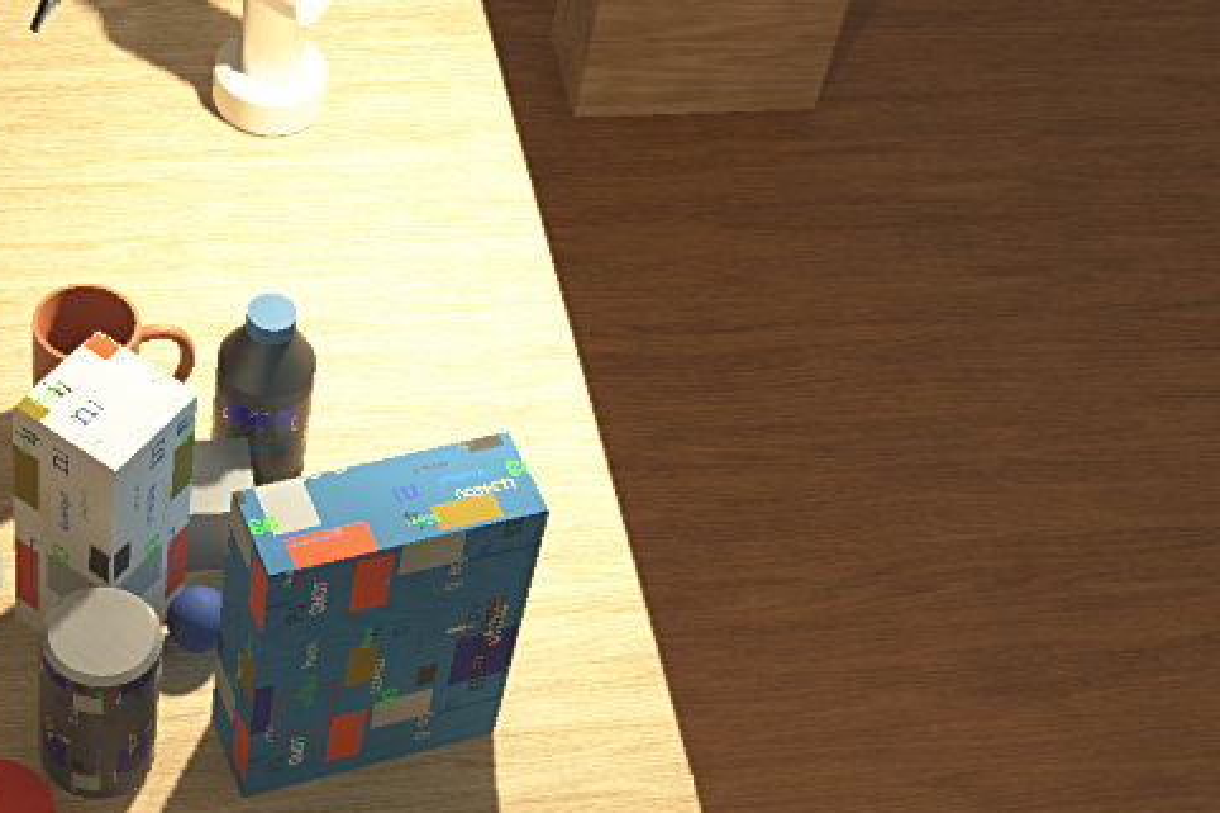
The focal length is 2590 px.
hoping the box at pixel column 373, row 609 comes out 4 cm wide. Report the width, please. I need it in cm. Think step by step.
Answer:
Distance ≈ 142.3 cm
Edges: (219, 649), (532, 578)
Size in pixels = sqrt((532 - 219)^2 + (649 - 578)^2) = 321 px
Real size = distance * size in pixels / focal length = 142.3 * 321 / 2590 = 17.6 cm
